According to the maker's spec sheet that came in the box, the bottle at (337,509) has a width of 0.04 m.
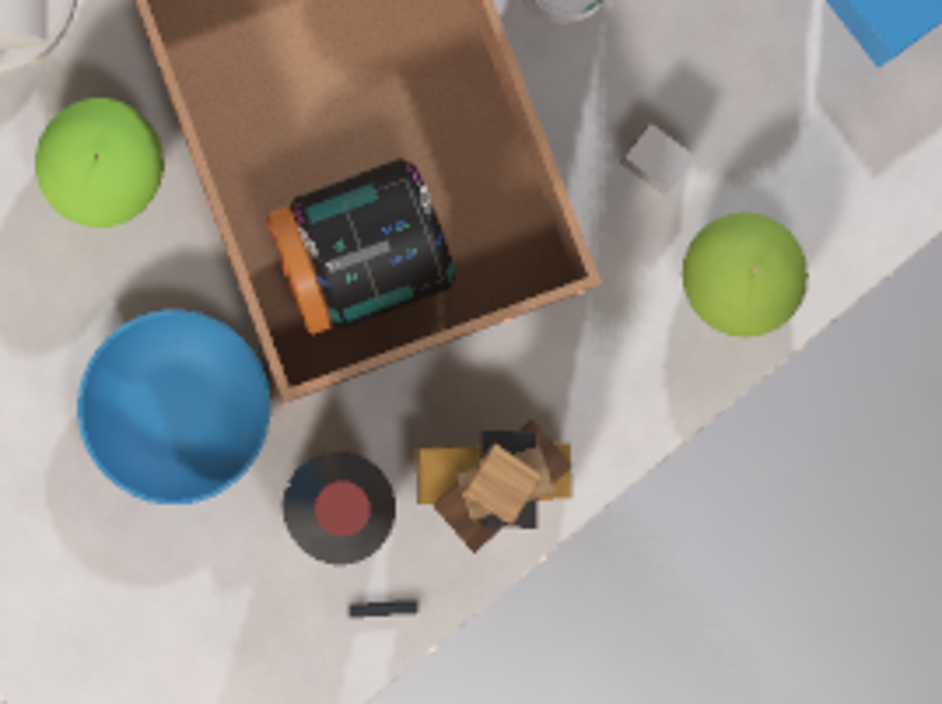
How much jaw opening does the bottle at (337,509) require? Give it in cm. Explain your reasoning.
Actual size ≈ 4.0 cm, as given
No estimate is needed, so the answer is 4.0 cm.
